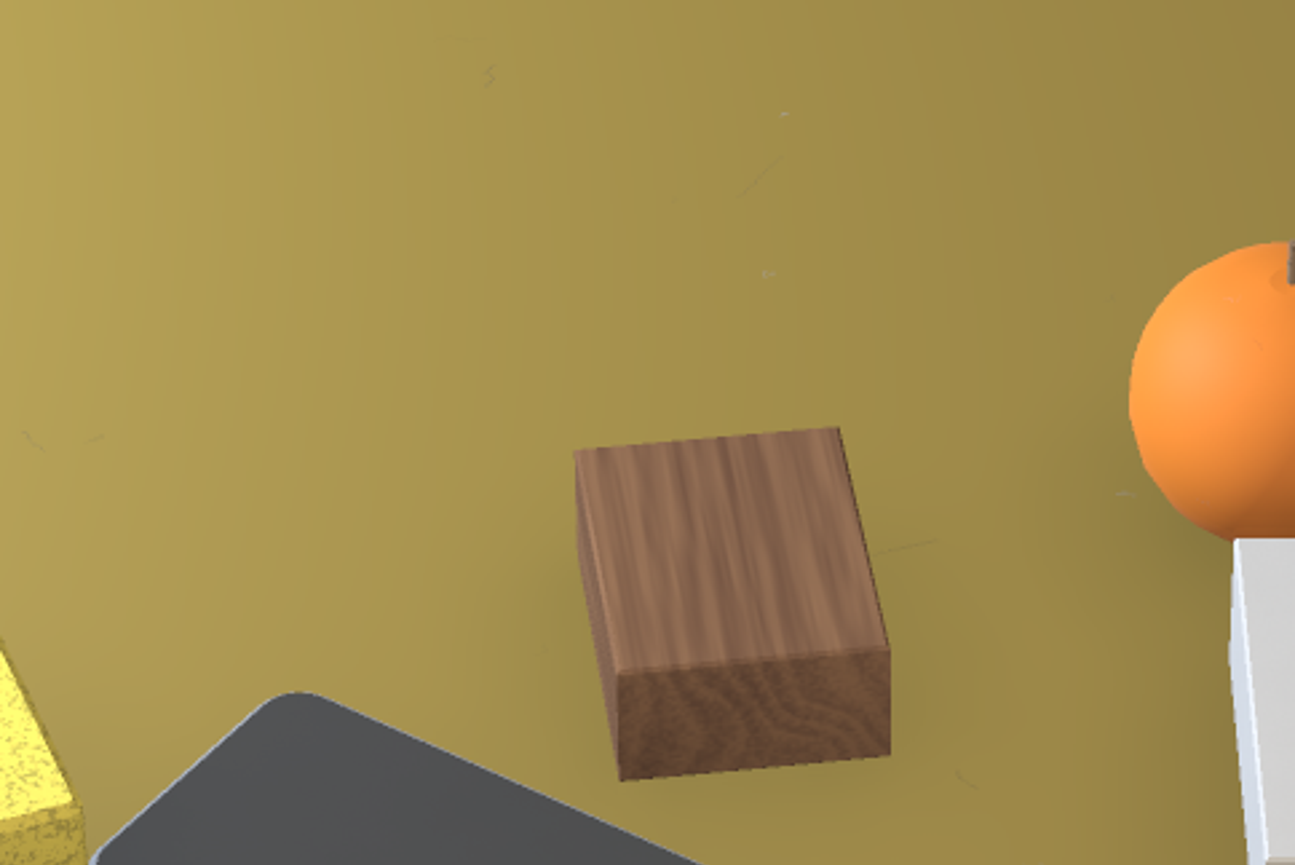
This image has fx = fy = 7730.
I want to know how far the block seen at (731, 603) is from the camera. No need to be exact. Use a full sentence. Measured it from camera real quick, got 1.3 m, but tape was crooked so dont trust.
Along the camera's viewing axis, the block seen at (731, 603) is 1.6 m out.
